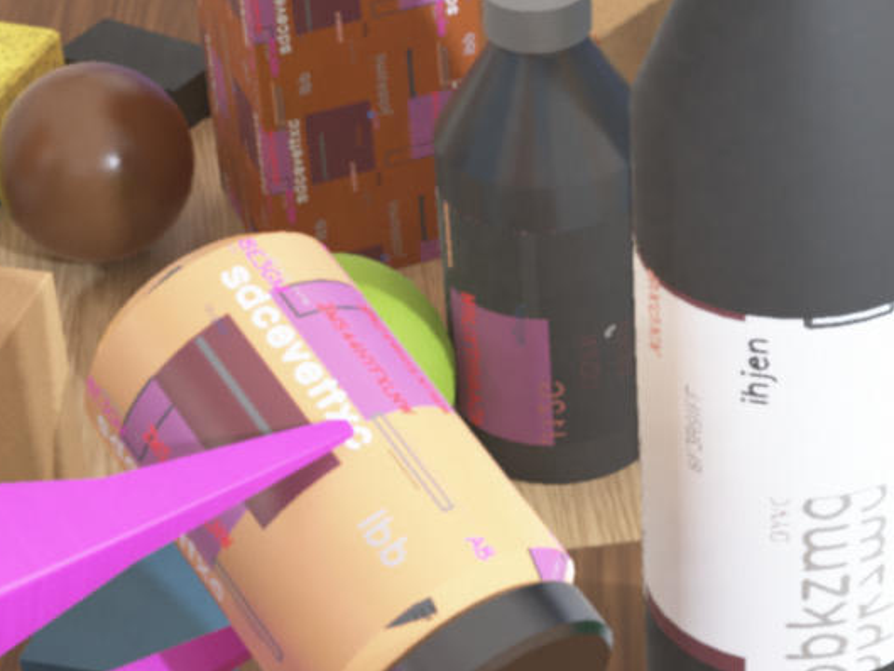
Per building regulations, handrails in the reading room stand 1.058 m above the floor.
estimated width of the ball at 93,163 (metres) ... 0.065
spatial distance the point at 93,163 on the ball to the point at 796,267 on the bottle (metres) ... 0.332
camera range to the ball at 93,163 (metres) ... 0.861
